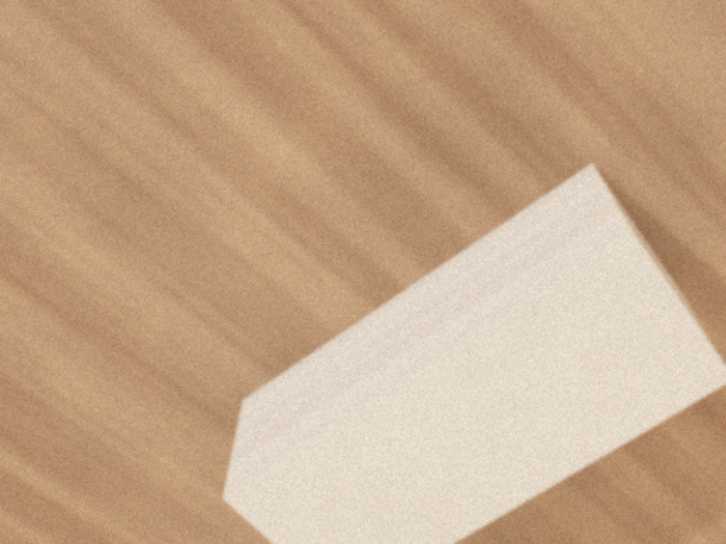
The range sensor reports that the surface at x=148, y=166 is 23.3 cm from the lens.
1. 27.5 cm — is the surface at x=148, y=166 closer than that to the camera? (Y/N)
Y
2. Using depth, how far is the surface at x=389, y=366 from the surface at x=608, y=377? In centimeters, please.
5 cm
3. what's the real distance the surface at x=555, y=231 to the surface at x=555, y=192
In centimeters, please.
1.9 cm
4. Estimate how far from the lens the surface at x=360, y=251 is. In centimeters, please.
24.2 cm
